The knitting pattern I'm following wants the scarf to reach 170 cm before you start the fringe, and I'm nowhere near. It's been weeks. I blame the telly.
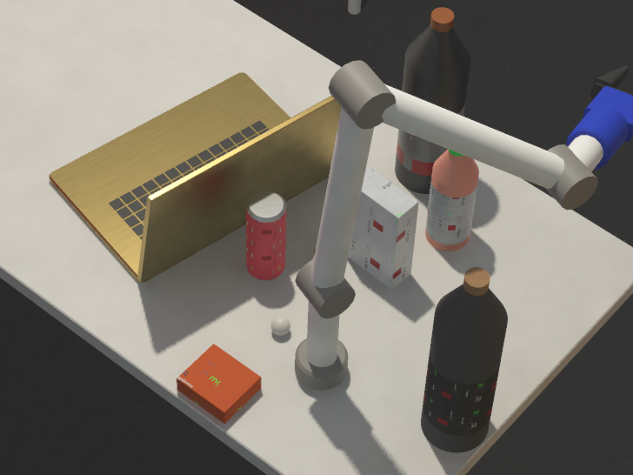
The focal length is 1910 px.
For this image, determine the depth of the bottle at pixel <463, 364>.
229 cm

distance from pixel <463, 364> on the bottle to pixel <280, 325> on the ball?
33 cm

